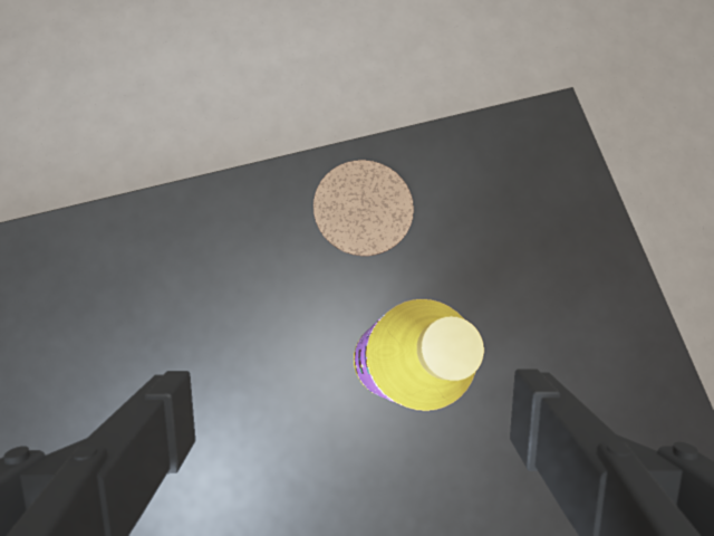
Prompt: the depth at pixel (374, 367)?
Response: ~0.273 m

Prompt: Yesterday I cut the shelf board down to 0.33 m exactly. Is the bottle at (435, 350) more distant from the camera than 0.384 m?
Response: no

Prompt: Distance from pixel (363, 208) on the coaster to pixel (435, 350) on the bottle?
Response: ~0.249 m

